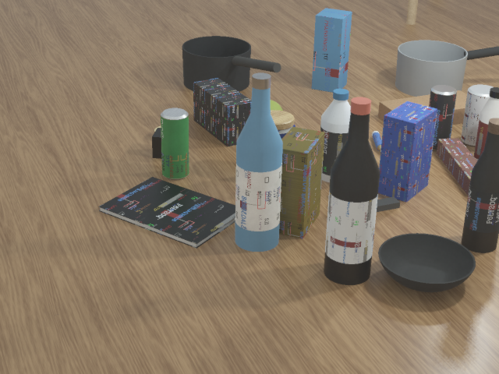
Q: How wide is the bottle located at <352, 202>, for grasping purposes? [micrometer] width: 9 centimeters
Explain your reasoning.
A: Actual span ≈ 9.0 cm (given)
So the width is 9.0 cm.
